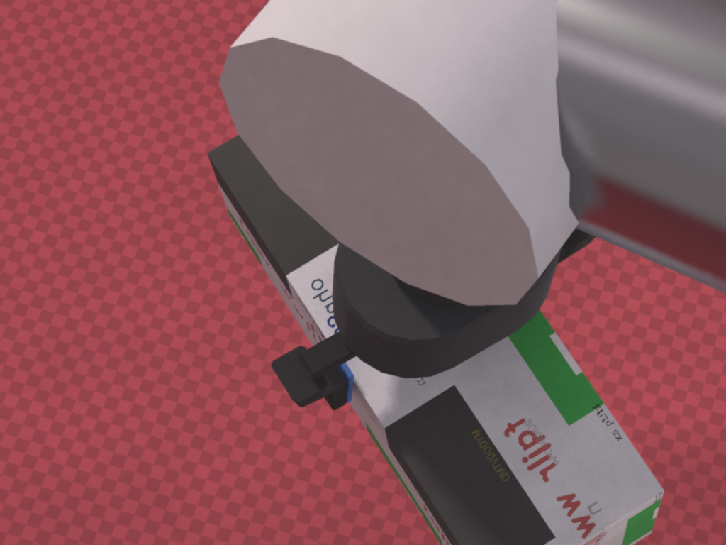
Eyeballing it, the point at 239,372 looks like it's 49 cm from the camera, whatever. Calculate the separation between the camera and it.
roughly 182 cm

